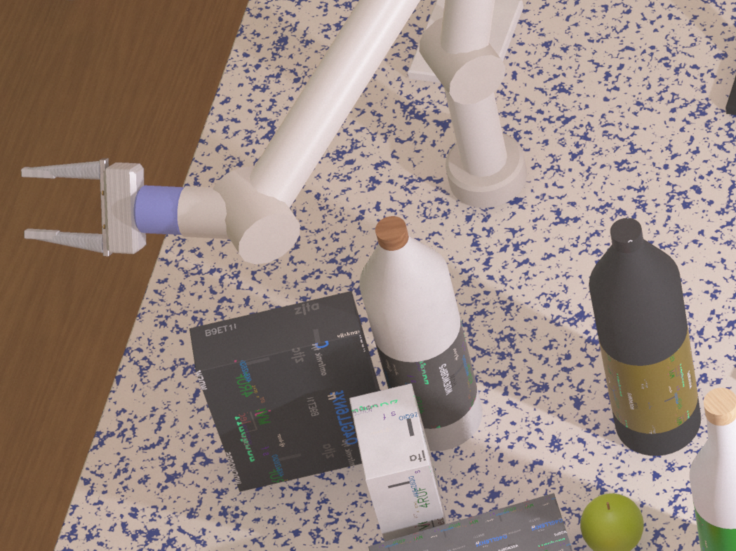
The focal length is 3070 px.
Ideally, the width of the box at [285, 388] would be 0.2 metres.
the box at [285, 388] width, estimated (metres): 0.17
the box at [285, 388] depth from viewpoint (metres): 3.02
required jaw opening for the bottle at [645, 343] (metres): 0.09
